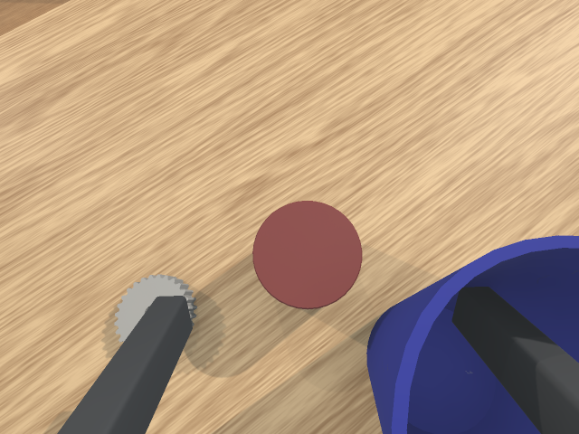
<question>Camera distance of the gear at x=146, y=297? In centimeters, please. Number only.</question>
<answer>14.3</answer>
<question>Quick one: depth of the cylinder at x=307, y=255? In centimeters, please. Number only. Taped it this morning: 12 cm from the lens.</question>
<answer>12</answer>
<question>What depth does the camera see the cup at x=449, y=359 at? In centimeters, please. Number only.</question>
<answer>13.3</answer>
